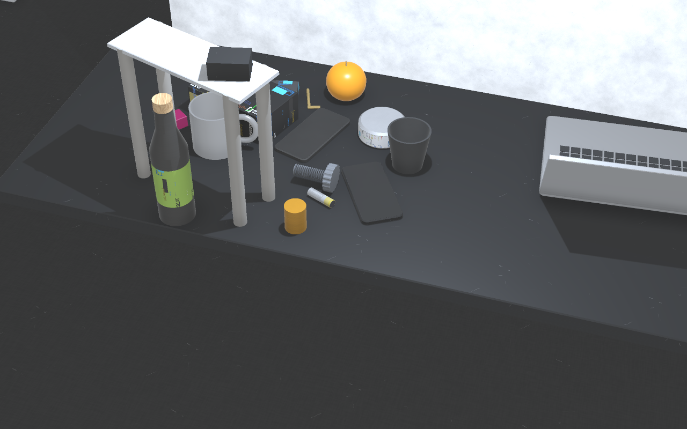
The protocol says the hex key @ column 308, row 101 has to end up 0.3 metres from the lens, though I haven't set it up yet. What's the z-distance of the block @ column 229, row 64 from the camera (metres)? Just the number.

1.5

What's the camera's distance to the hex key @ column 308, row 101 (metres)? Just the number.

1.9

